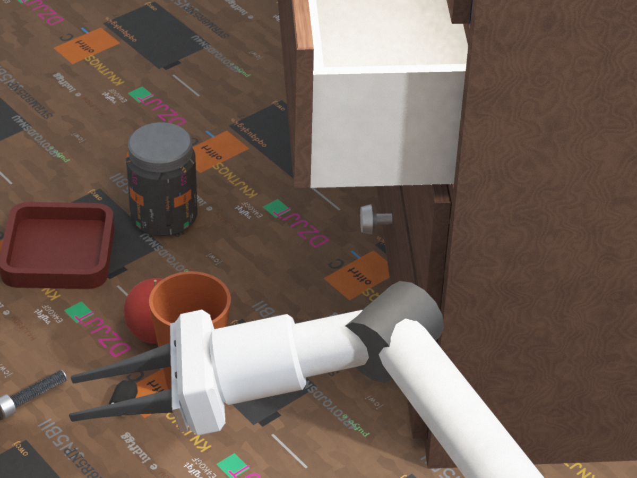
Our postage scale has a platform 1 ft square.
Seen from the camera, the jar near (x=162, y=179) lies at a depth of 5 ft.
